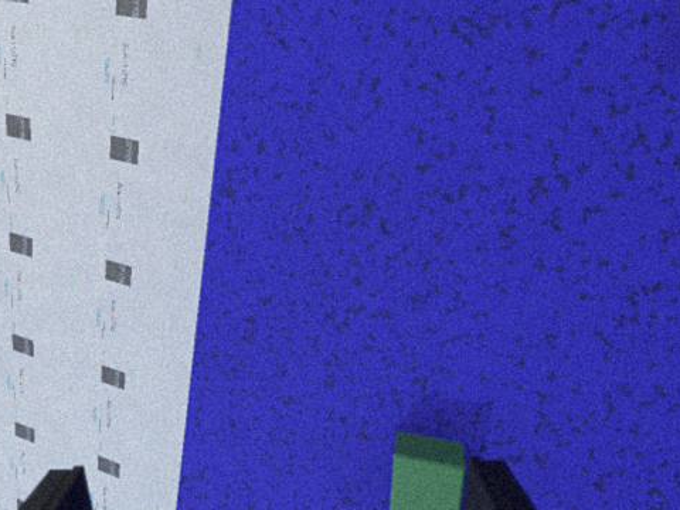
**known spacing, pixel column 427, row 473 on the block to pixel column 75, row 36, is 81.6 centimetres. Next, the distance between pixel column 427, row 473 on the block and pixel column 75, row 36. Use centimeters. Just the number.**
81.6

